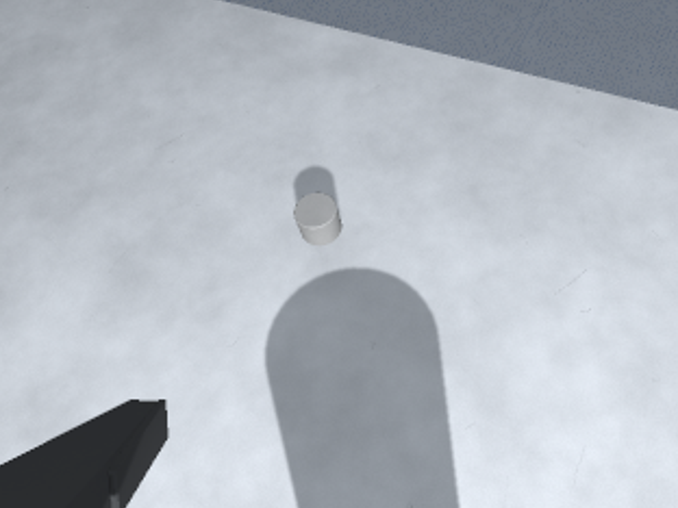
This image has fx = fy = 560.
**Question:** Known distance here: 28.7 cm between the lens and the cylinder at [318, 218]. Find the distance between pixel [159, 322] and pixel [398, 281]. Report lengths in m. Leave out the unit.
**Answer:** 0.123

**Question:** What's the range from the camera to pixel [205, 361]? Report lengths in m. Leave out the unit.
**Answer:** 0.278

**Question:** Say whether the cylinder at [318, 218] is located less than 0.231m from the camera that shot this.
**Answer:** No.

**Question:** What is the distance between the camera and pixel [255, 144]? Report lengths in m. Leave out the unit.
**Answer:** 0.344

